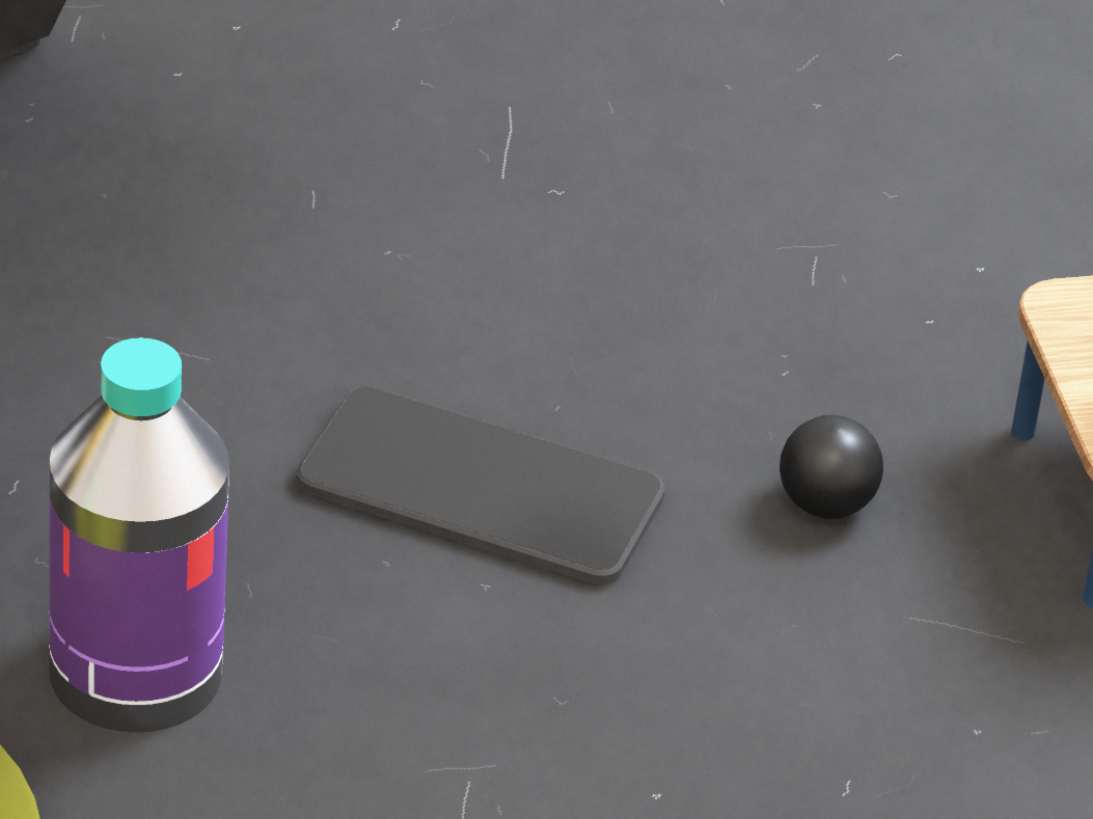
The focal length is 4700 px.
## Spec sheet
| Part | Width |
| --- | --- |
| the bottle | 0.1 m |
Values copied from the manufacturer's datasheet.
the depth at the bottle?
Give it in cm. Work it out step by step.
Real size ≈ 10.0 cm, as given
Edge pixels: (49, 533), (226, 537)
Size in pixels = √((226 - 49)² + (537 - 533)²) = 177 px
Distance = focal length · real size / size in pixels = 4700 · 10.0 / 177 = 265.5 cm
